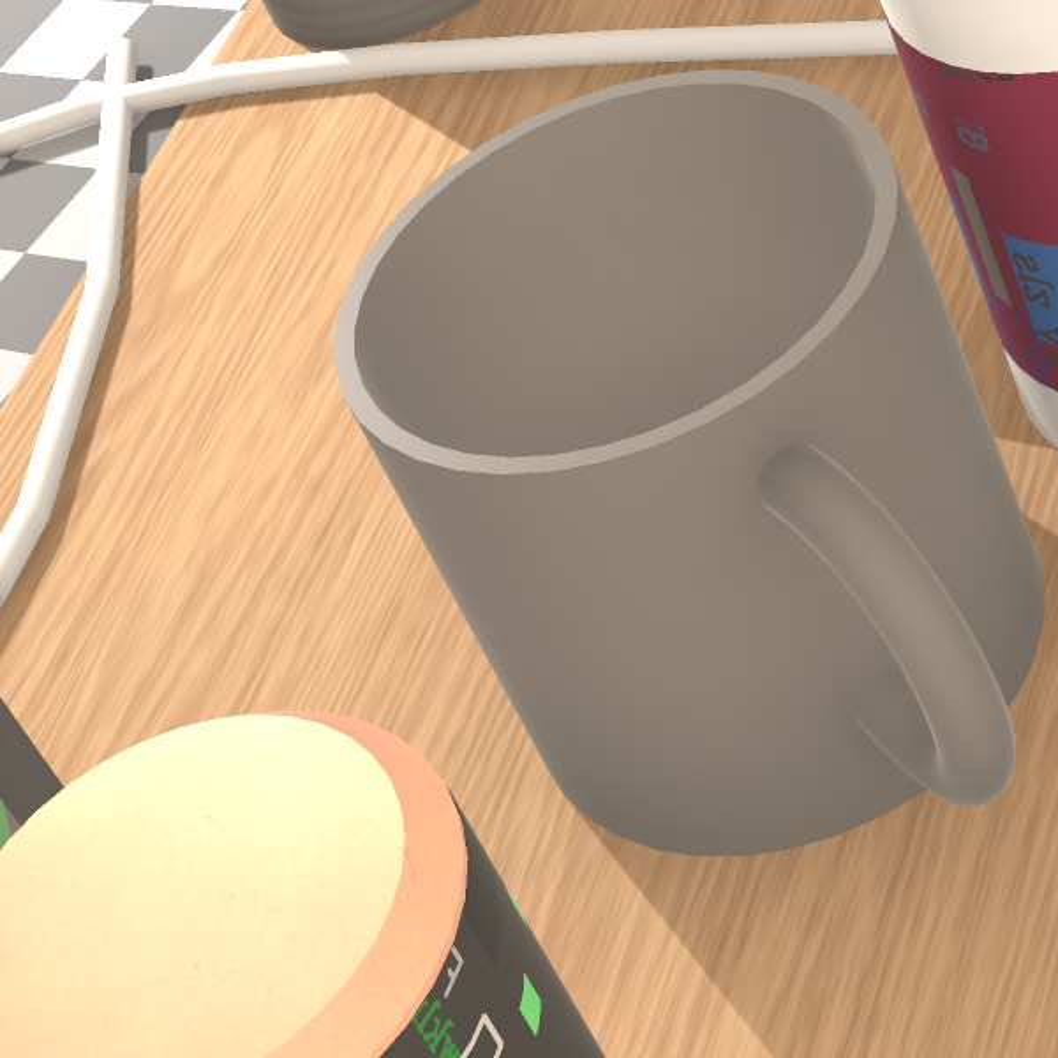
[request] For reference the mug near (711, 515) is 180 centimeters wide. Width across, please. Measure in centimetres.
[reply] I think there's been a mix-up: it looks like 7.7 centimeters, not 180 centimeters.
